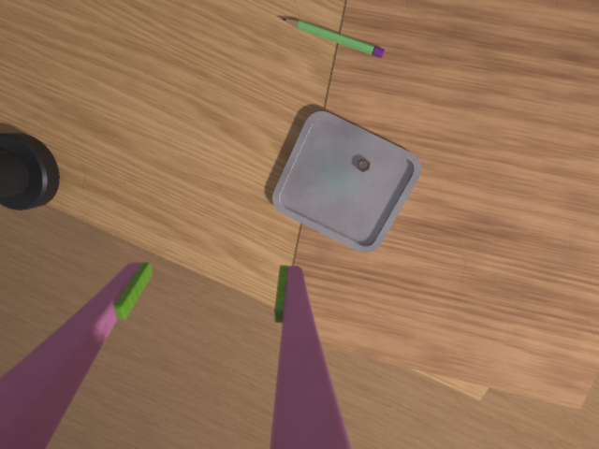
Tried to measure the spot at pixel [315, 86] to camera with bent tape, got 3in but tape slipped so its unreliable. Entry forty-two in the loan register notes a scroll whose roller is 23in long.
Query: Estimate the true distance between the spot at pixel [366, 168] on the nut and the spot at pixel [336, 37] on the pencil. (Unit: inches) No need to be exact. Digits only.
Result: 5
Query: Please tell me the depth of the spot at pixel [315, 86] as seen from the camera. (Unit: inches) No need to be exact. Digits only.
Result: 15
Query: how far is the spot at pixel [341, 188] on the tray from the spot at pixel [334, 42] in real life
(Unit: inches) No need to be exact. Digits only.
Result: 6
